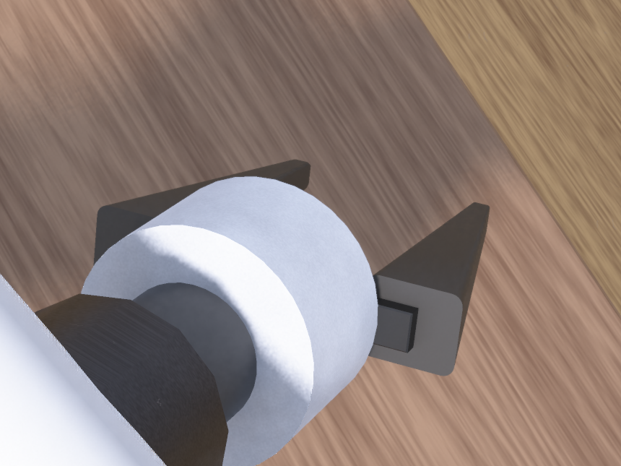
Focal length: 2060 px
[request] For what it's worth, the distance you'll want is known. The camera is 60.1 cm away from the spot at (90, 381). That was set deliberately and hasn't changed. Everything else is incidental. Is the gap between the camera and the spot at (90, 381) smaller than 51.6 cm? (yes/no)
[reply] no
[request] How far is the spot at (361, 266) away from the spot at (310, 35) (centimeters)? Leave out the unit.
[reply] 47.8
